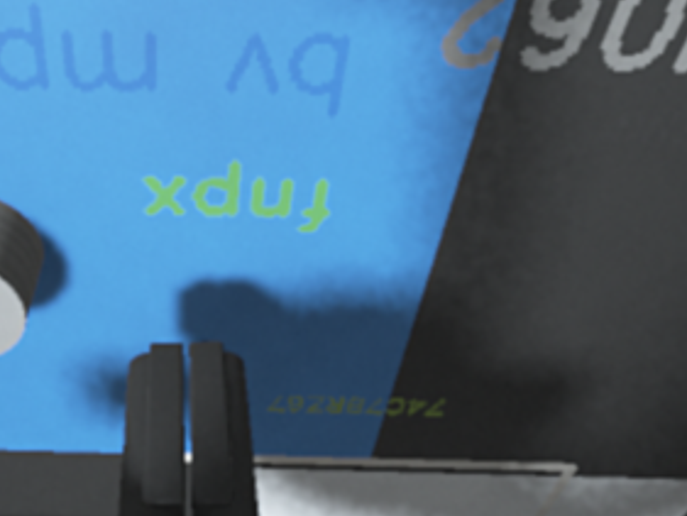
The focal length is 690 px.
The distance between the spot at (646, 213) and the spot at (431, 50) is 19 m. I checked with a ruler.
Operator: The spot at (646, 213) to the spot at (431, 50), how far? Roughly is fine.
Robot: 19 m can't be right. It looks like about 0.07 m.
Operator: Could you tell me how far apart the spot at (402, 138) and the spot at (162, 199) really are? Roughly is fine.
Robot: 0.05 m
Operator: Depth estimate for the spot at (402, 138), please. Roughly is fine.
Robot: 0.15 m
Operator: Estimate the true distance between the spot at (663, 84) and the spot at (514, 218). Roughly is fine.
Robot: 0.04 m
